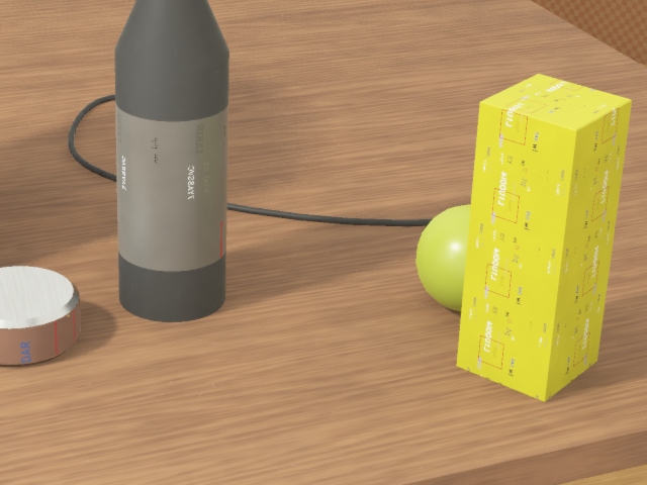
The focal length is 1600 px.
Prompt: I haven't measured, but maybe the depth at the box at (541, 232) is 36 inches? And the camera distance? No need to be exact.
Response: 39 inches

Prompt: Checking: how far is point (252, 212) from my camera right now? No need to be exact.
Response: 50 inches

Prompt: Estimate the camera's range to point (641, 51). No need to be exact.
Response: 177 inches

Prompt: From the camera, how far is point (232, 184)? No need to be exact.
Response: 52 inches

